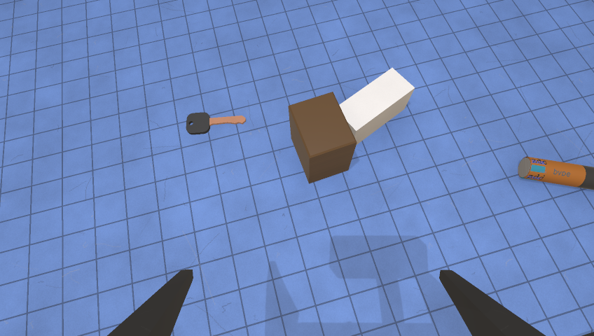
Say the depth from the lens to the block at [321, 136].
It's 9.3in away.
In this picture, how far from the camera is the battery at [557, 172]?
Estimated at 10.3in.
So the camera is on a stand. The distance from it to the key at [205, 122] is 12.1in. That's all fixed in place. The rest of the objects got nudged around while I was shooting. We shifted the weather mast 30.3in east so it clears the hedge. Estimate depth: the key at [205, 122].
12.1in, going by the figure you gave.
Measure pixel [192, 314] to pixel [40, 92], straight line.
Straight line: 10.6in.
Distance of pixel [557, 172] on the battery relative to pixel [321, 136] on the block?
It comes to 7.6in.
